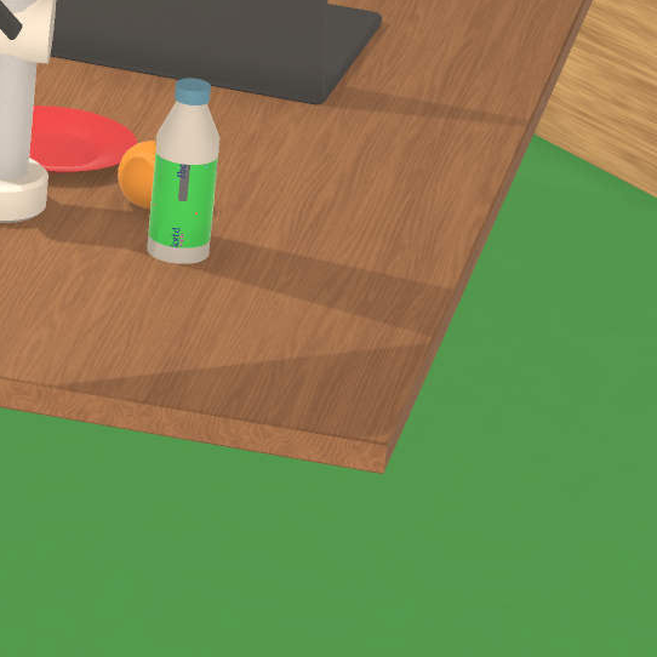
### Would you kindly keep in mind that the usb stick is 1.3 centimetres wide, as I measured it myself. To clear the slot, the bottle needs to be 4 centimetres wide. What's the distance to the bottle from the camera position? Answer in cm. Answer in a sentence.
That's 460 centimetres.

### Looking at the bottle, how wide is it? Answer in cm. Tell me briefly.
Close to 5 centimetres.

